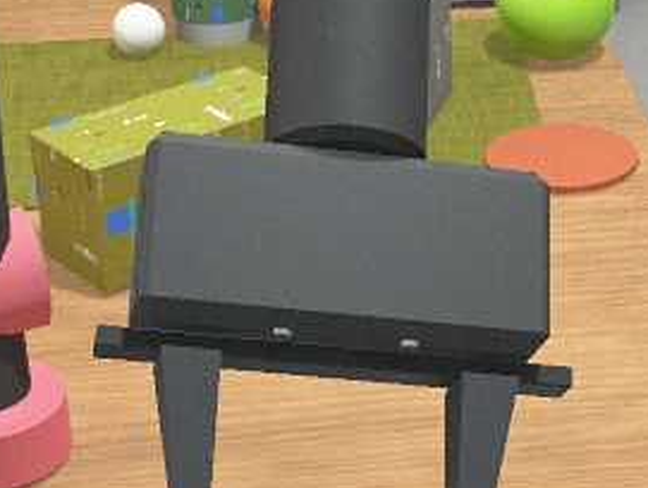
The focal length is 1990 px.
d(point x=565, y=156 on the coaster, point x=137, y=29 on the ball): 32.4 cm.
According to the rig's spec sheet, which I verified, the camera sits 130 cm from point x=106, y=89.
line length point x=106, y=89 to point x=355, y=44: 77.4 cm.
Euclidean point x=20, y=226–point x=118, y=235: 17.3 cm.
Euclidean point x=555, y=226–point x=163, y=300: 60.5 cm.
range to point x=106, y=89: 130 cm.
